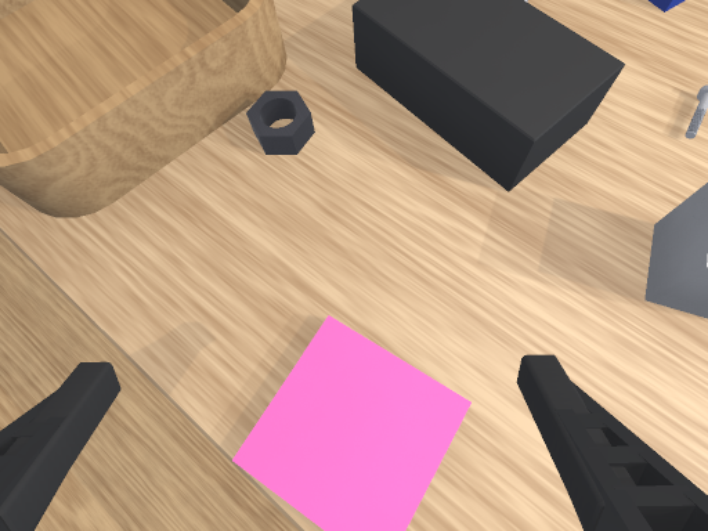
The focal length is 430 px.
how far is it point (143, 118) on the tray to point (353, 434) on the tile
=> 0.187 m
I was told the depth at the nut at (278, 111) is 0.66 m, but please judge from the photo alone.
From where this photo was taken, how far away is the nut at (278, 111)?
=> 0.257 m
